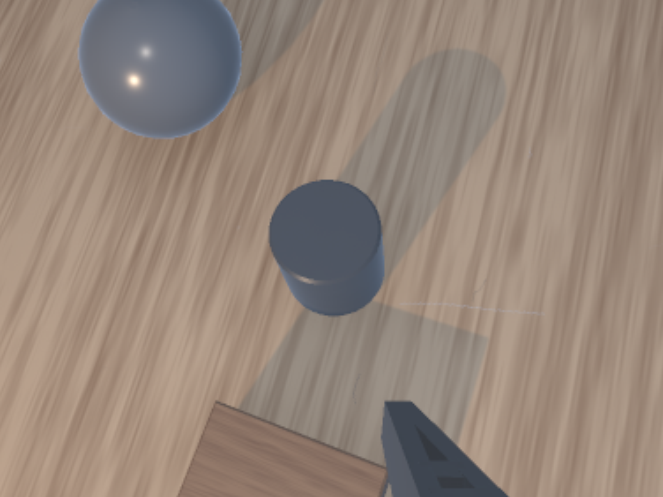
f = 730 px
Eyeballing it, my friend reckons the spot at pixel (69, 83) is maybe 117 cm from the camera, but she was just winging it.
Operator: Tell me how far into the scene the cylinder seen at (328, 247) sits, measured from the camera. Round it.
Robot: That's 27 cm.
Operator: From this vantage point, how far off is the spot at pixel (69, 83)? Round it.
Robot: It's about 36 cm away.
